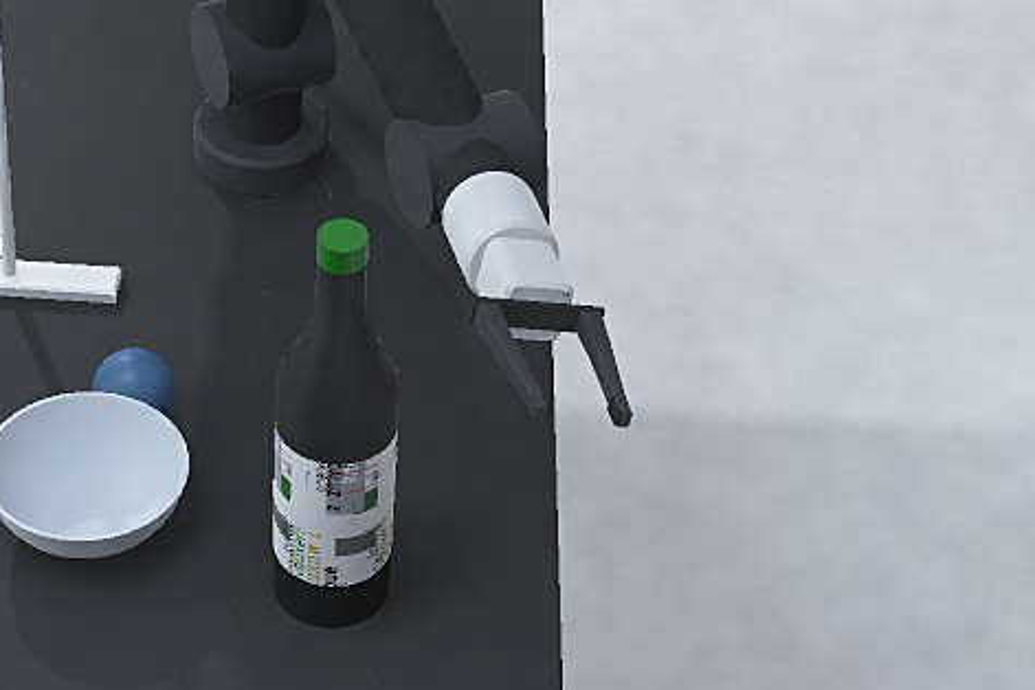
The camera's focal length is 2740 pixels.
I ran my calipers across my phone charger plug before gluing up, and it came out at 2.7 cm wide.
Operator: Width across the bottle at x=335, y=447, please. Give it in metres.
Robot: My estimate is 0.07 m.
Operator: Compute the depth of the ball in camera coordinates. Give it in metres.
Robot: It's roughly 1.85 m from the lens.
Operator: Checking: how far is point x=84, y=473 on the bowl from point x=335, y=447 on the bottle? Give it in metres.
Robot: It comes to 0.26 m.
